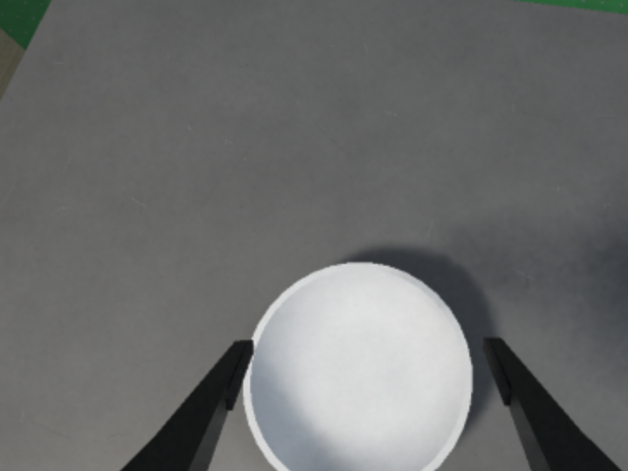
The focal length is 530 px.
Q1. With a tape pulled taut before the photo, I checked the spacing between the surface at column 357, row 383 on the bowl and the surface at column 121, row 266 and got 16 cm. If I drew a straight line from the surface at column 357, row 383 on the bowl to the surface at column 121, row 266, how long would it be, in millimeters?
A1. 160 millimetres

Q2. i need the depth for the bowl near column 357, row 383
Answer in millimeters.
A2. 286 millimetres

